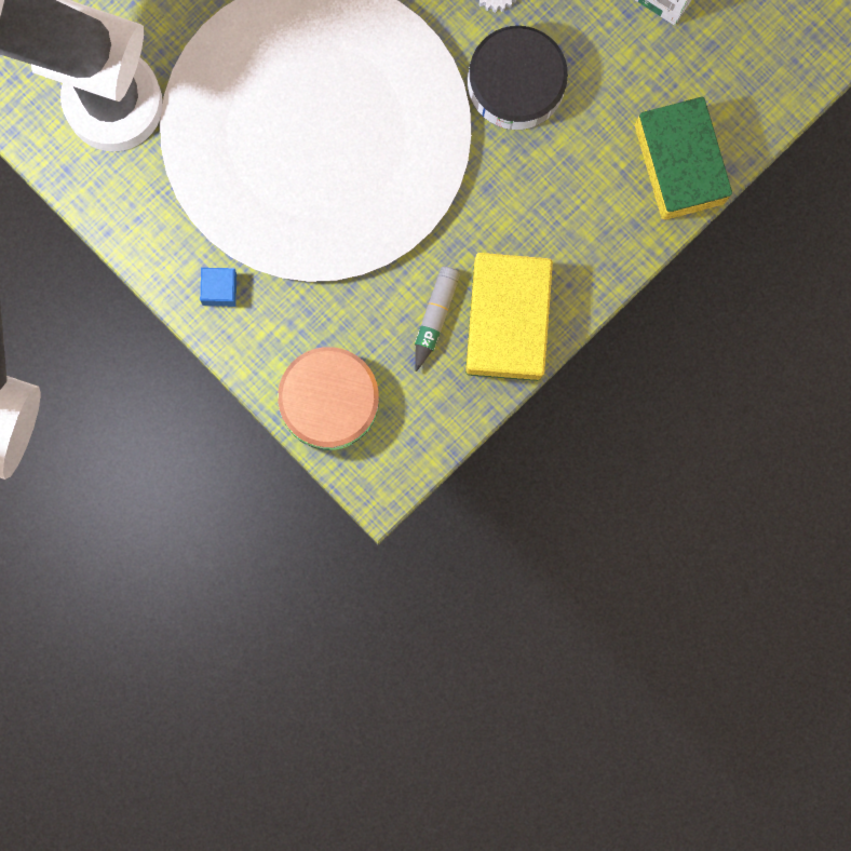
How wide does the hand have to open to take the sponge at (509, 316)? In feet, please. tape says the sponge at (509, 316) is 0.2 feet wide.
0.2 feet
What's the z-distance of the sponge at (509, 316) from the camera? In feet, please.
~5.2 feet
